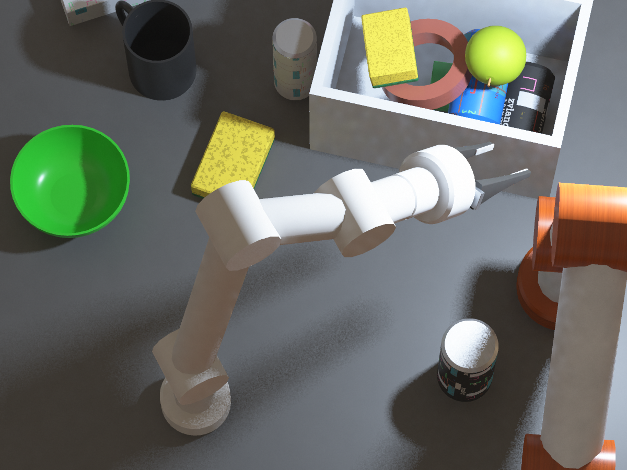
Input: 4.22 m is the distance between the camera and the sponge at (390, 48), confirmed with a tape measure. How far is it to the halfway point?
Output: 2.11 m.
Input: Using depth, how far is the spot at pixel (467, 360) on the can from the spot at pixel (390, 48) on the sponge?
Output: 0.53 m.
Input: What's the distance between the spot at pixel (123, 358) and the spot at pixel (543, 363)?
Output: 0.68 m.
